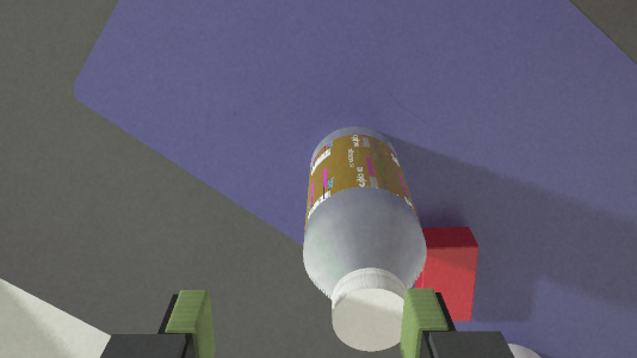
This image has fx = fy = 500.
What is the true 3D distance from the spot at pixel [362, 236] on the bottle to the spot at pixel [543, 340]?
around 0.249m
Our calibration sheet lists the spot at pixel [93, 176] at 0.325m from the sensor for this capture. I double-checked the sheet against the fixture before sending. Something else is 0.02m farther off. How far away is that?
0.345m
